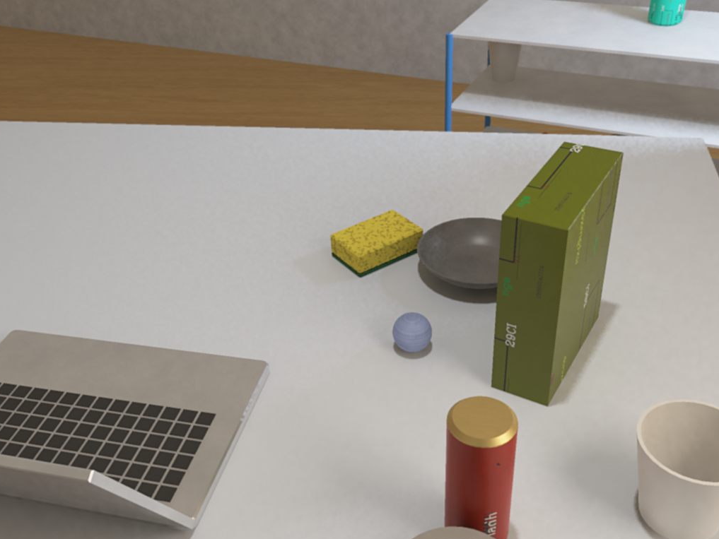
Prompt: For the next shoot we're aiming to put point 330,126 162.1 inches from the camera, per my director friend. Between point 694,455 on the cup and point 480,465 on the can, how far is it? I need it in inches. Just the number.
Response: 8.6

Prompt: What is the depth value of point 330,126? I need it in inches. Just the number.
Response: 133.8

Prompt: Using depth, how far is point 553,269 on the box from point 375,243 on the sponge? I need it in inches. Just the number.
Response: 12.8

